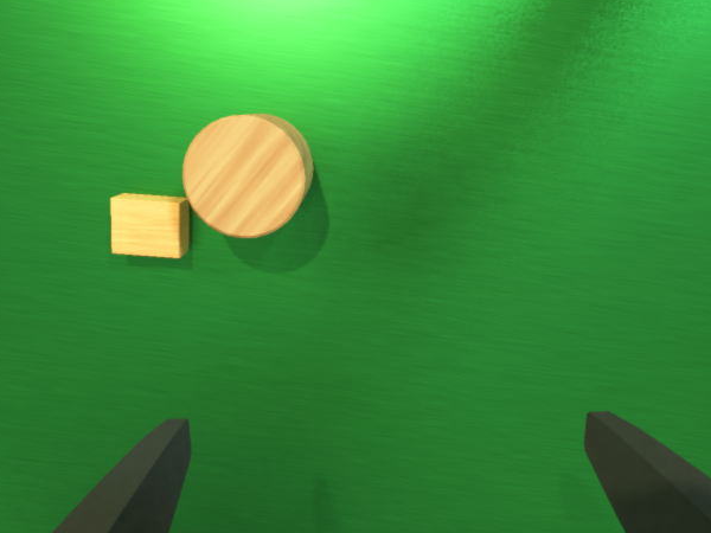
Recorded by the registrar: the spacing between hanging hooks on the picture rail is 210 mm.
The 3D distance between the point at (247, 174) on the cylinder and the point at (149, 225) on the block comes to 62 mm.
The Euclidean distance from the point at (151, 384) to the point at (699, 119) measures 285 mm.
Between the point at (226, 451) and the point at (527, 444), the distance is 153 mm.
